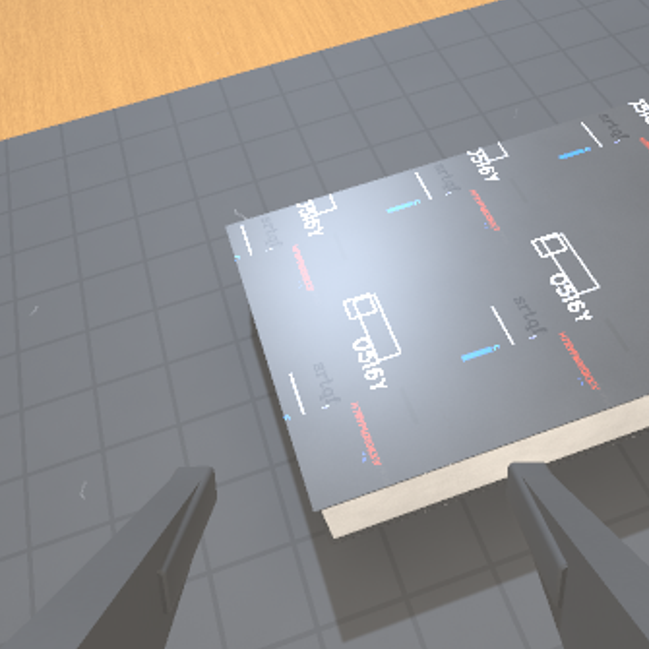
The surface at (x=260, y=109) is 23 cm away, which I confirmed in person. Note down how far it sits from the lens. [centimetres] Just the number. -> 23
